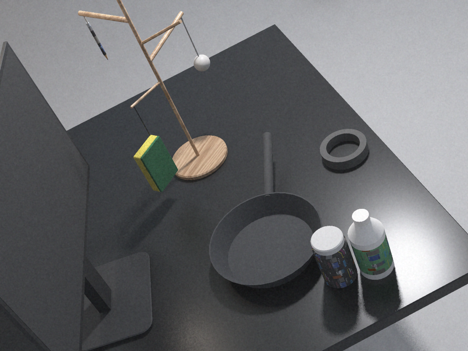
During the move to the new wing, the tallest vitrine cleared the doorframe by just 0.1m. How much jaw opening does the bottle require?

0.06m

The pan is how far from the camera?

1.49m

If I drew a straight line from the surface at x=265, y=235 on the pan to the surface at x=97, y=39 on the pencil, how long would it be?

0.58m

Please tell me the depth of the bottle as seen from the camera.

1.26m

